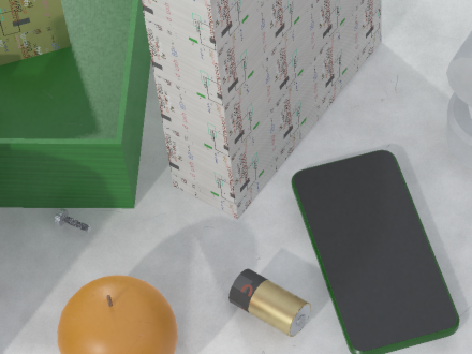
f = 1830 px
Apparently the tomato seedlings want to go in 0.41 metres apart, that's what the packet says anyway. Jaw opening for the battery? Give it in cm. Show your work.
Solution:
Distance ~ 121.7 cm
Edges: (260, 319), (278, 286)
Size in pixels = sqrt((278 - 260)**2 + (319 - 286)**2) = 38 px
Real size = distance * size in pixels / focal length = 121.7 * 38 / 1830 = 2.5 cm
